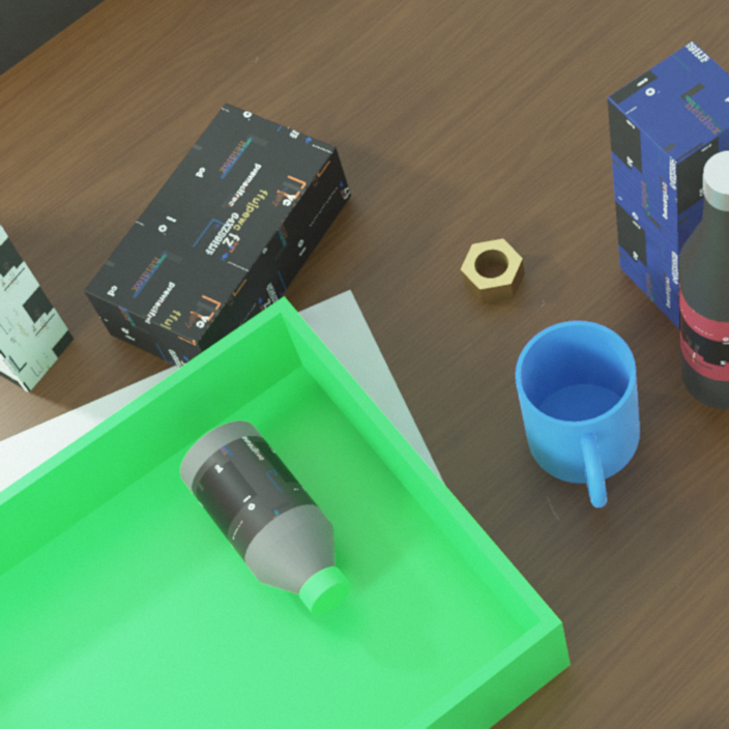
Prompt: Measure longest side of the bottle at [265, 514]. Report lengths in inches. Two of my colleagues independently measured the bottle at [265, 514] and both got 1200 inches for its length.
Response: 1200 inches can't be right. It looks like about 6 inches.

